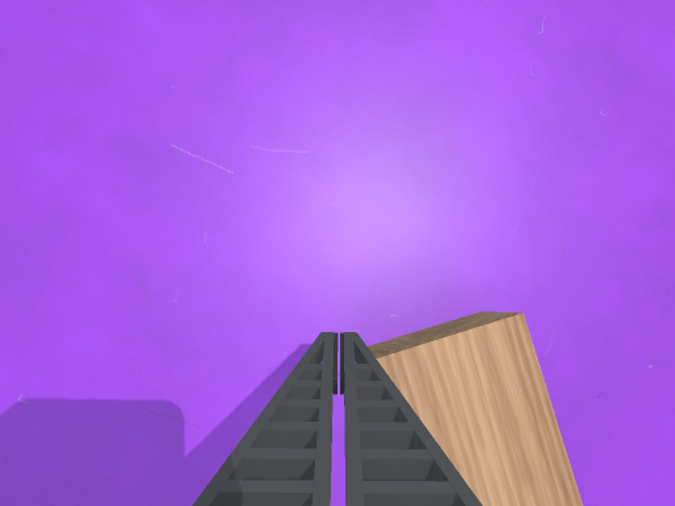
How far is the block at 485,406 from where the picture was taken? 156mm.
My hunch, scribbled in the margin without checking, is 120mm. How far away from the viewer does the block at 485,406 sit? 156mm.
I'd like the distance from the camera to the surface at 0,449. 166mm.
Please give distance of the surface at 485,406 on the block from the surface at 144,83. 172mm.
